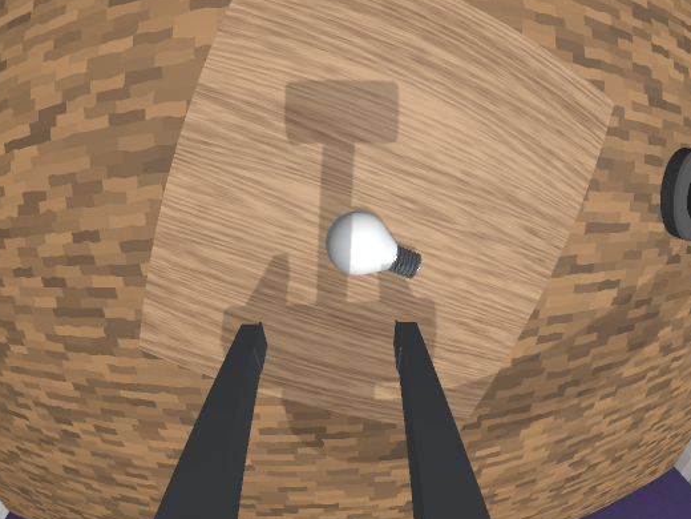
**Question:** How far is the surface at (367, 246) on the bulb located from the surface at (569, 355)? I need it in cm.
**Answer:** 23.3 centimeters

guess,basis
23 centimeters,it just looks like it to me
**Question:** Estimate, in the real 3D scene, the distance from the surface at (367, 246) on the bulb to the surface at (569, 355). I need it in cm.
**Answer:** 23.3 centimeters

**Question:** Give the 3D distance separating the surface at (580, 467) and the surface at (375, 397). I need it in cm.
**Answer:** 34 centimeters

